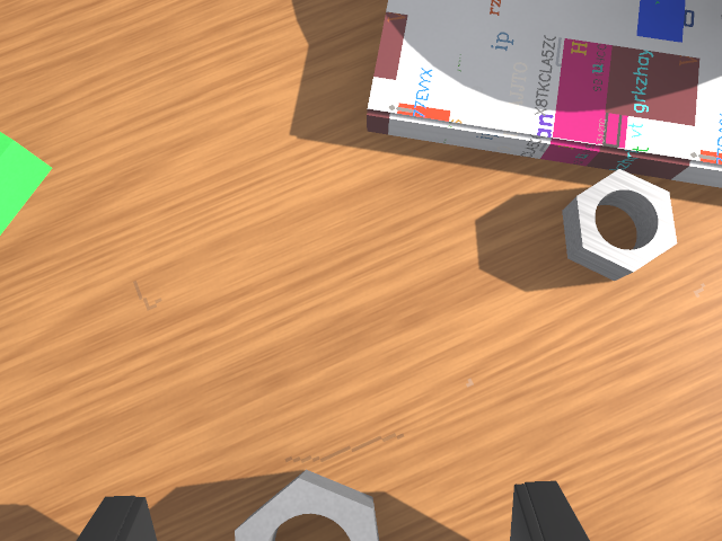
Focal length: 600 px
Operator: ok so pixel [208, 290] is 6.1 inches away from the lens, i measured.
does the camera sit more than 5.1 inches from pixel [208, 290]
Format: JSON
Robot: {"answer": true}
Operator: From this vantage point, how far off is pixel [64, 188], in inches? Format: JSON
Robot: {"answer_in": 6.4}
